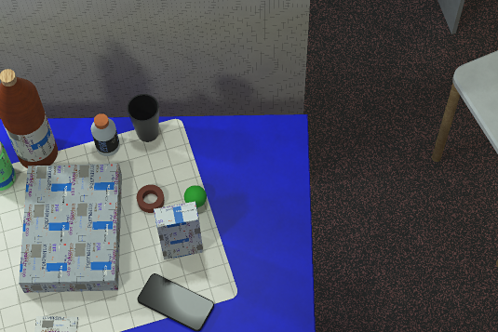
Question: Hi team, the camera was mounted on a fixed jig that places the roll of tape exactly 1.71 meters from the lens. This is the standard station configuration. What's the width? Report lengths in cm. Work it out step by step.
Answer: Depth = 171.0 cm, as given
Edge pixels: (137, 198), (164, 198)
Apparent span = 164 − 137 = 27 px
Focal length ≈ 1090 px
Real span = depth × apparent span ÷ focal length = 171.0 × 27 ÷ 1090 = 4.2 cm
